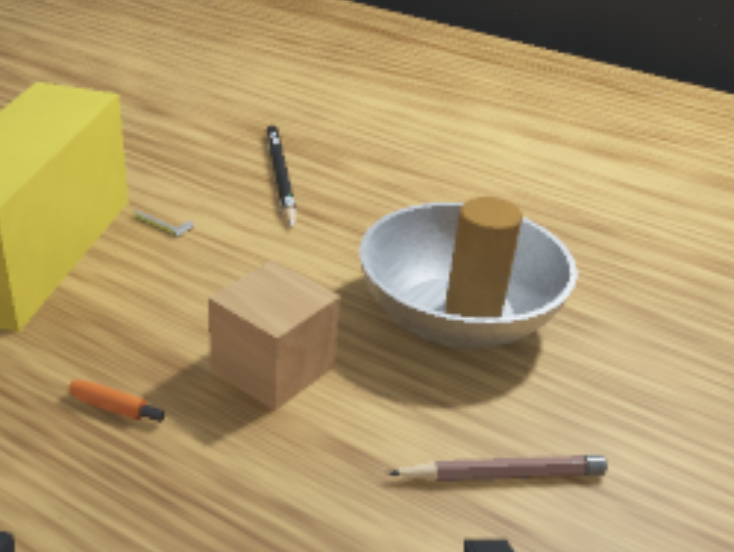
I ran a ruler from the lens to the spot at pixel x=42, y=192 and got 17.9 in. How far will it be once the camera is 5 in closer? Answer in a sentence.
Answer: That comes to 12.9 in.
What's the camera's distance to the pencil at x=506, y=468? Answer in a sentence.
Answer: The camera is 15.6 in from the pencil at x=506, y=468.
